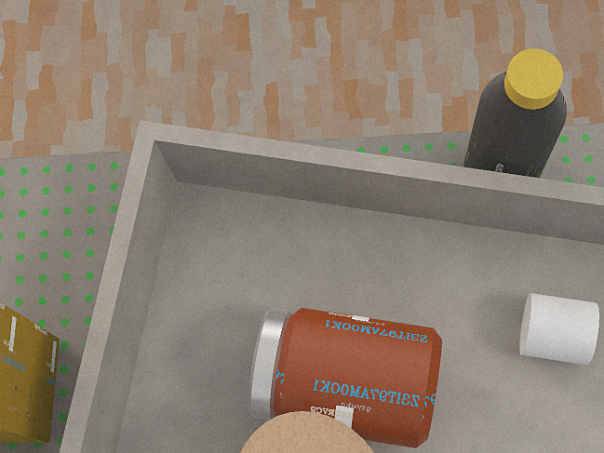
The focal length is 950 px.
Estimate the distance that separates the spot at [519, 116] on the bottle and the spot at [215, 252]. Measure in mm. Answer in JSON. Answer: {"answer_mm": 228}
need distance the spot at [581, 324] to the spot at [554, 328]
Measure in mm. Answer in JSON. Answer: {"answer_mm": 17}
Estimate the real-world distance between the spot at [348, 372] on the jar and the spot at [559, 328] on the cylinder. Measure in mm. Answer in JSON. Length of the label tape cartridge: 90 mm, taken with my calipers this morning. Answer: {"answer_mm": 137}
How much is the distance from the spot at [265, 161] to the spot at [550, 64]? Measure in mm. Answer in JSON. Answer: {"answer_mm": 183}
